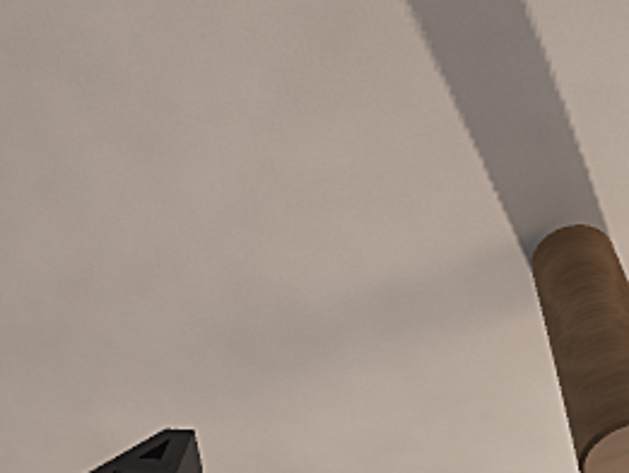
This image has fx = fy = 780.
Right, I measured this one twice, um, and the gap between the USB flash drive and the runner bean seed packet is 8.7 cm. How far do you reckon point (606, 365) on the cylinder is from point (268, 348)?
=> about 10.7 cm
